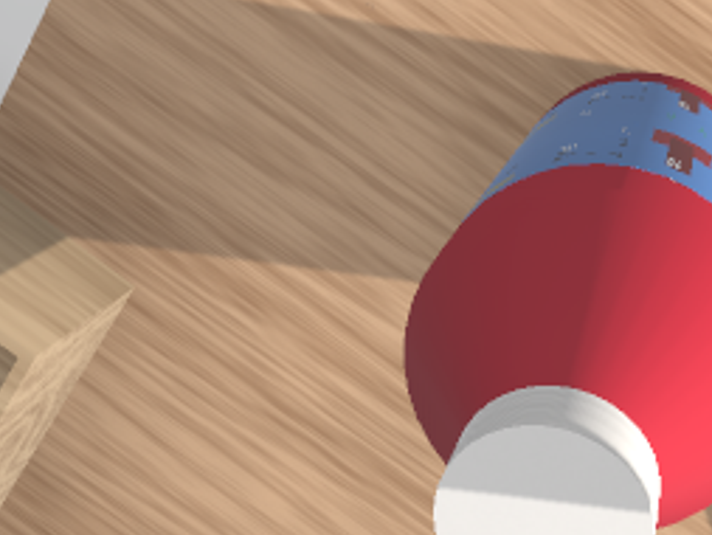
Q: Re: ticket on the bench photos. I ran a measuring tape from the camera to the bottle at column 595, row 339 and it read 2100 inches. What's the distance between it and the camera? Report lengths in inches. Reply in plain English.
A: 2100 inches can't be right. It looks like about 6.8 inches.
